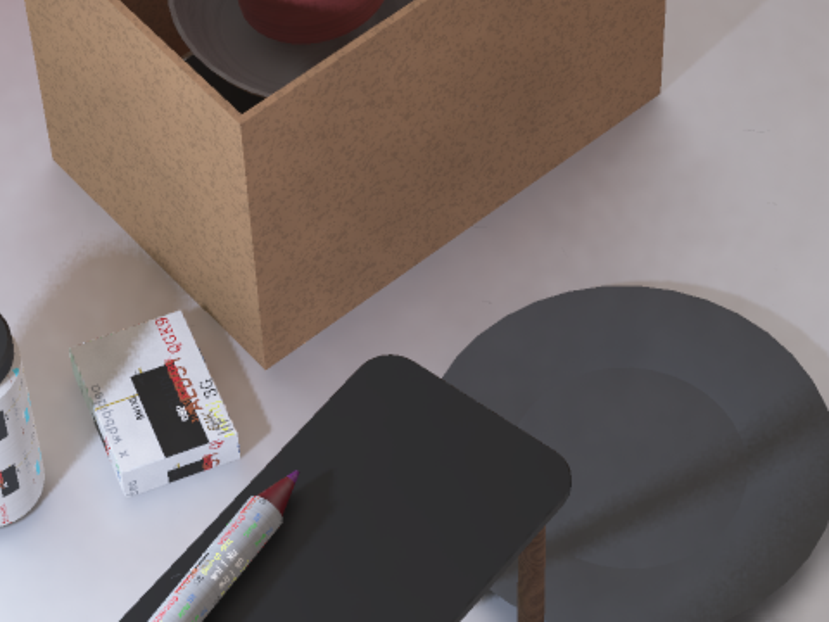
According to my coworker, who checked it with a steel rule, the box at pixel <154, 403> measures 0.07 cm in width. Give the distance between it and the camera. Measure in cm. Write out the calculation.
0.07 cm can't be right, so I'll go by the picture.
True size ~ 6.8 cm
Opposite edges: (97, 427), (212, 378)
Size in pixels = sqrt((212 - 97)**2 + (427 - 378)**2) = 125 px
Focal length ~ 3290 px
Distance from the camera = focal length * true size / size in pixels = 3290 * 6.8 / 125 = 179.0 cm
